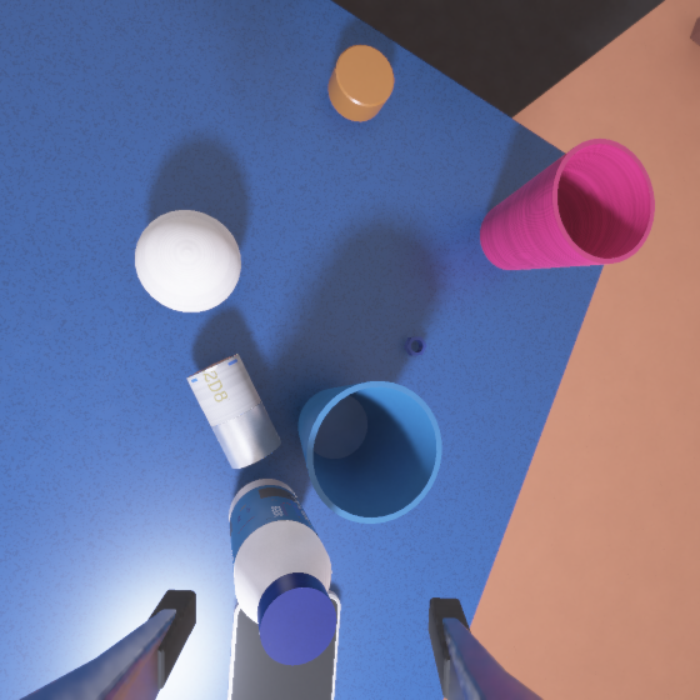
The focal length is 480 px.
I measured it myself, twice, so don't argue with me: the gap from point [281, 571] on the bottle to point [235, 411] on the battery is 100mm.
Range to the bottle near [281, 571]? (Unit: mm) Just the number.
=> 202
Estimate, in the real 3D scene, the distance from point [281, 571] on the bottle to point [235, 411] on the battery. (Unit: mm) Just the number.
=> 100
